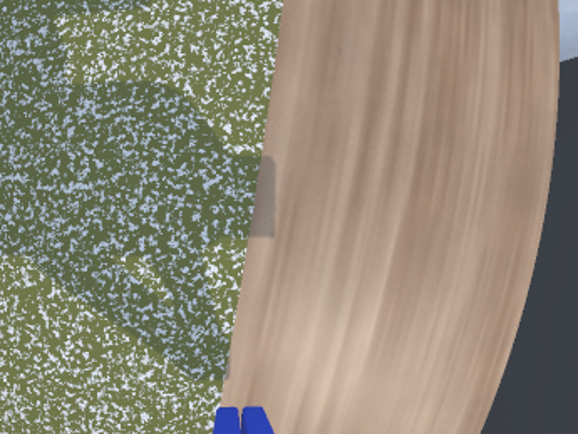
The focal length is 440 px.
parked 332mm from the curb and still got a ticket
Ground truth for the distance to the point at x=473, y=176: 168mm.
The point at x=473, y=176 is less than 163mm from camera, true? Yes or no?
no
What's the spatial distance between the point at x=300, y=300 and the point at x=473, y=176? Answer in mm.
85mm
